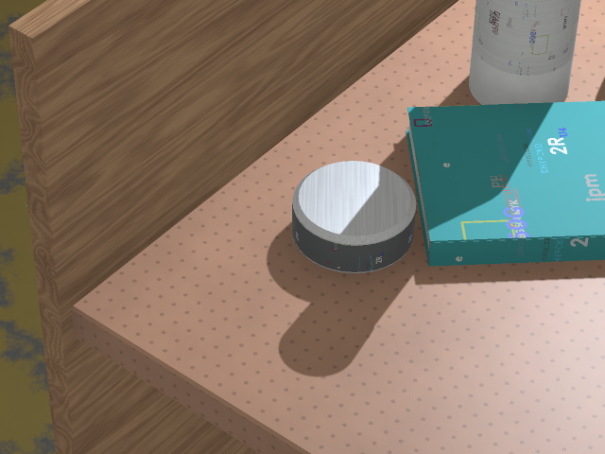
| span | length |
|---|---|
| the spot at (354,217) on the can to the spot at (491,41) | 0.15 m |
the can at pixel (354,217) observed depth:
1.02 m.
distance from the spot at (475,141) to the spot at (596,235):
0.1 m.
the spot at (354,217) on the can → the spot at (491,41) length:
0.15 m.
